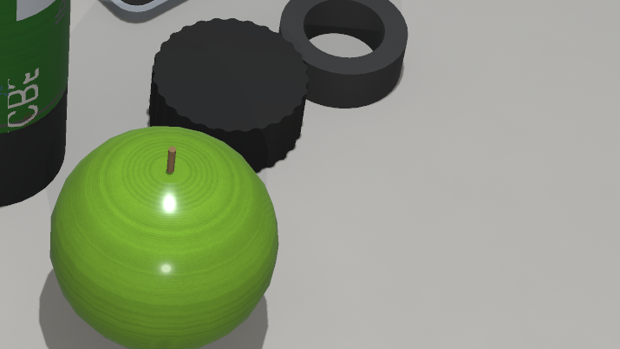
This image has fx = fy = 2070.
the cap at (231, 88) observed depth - 0.77 m.
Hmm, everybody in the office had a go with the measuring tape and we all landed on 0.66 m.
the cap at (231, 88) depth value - 0.66 m.
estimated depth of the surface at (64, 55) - 0.62 m.
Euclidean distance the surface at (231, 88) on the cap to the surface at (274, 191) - 0.04 m.
